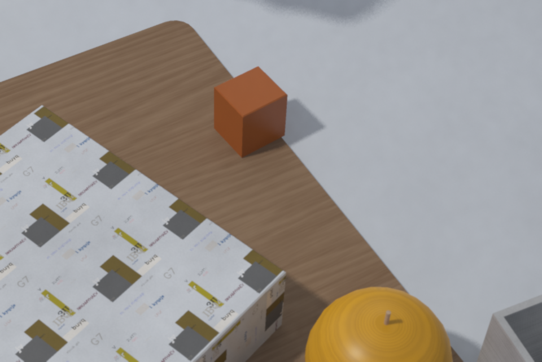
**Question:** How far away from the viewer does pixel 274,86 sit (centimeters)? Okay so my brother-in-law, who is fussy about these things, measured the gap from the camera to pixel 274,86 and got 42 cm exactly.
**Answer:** 42 cm

